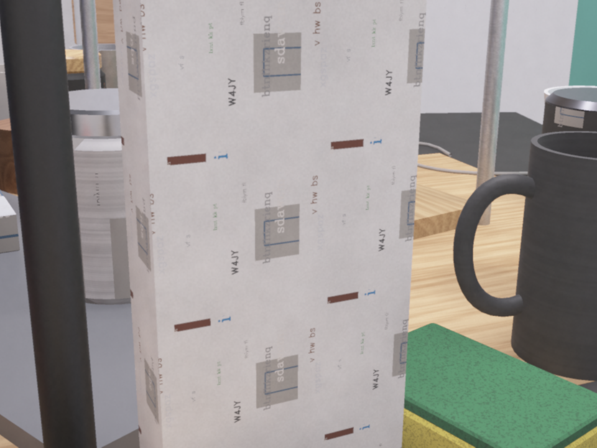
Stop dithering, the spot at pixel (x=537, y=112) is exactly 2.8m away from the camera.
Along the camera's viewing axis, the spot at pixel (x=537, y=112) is 2.8m out.
